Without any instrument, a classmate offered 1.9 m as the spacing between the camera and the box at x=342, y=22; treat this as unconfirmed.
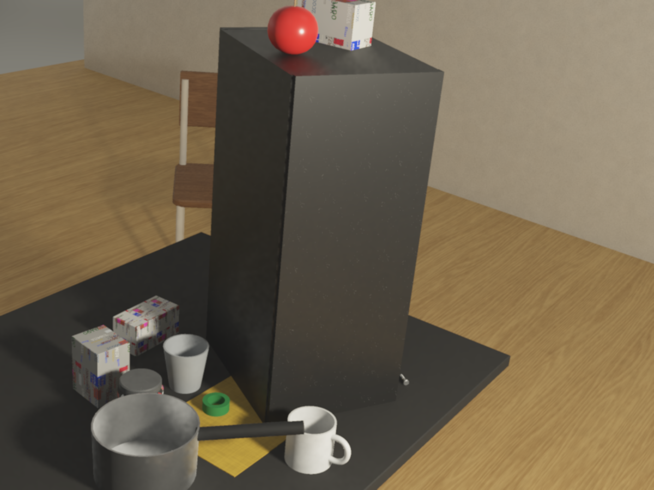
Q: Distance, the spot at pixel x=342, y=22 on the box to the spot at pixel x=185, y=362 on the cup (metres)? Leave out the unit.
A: 0.7
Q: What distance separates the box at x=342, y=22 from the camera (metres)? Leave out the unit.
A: 1.6
